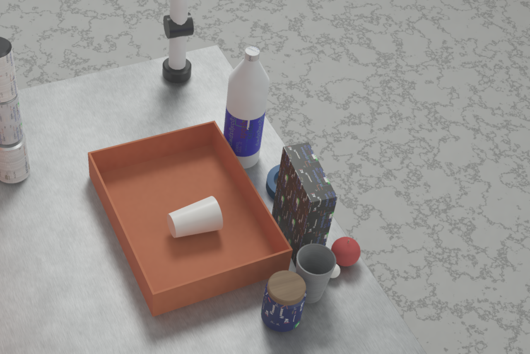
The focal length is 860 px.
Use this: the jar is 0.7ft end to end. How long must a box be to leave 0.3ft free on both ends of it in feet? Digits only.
1.3

